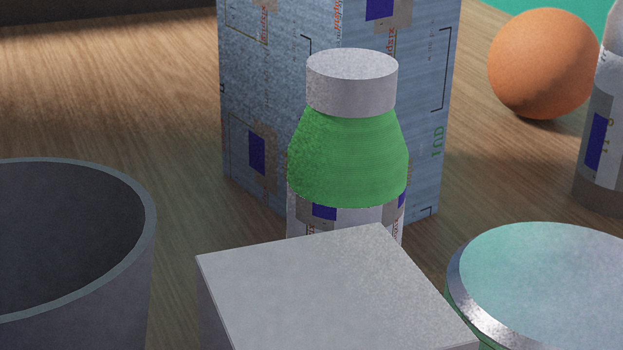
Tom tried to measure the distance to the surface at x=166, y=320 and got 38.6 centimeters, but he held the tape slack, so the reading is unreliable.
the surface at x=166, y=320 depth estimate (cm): 29.8
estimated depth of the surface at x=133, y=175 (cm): 40.1
